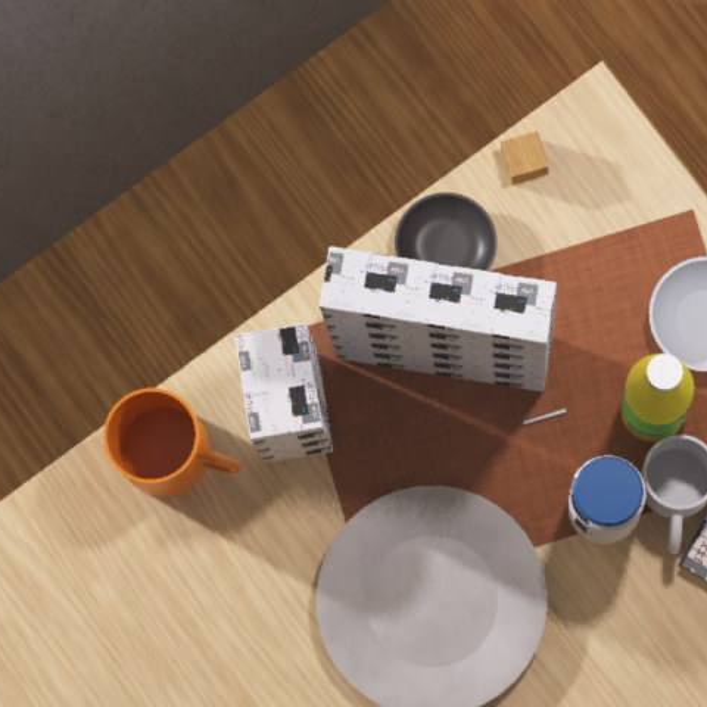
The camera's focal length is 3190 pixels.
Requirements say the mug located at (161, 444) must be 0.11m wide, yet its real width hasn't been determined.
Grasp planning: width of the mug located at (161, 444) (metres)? ~0.1m
